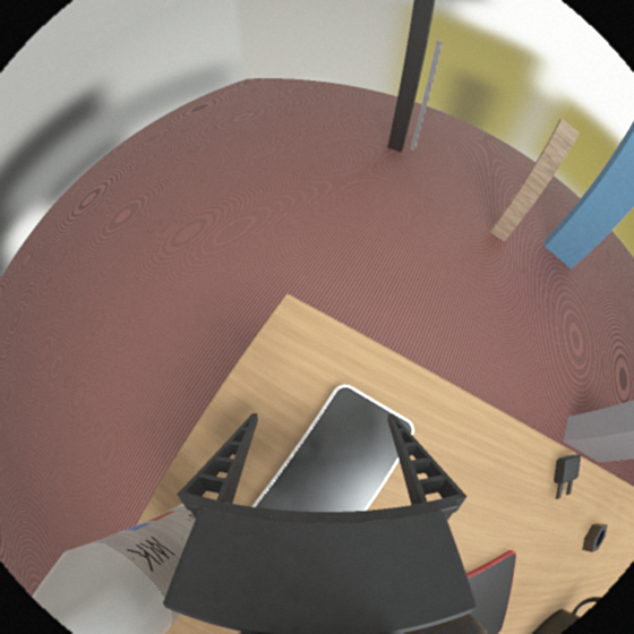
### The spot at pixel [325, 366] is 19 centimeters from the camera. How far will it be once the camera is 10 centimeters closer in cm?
9 centimeters

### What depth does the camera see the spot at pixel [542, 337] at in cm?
approx. 108 centimeters

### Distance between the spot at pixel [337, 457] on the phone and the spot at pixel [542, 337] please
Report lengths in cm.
approx. 165 centimeters

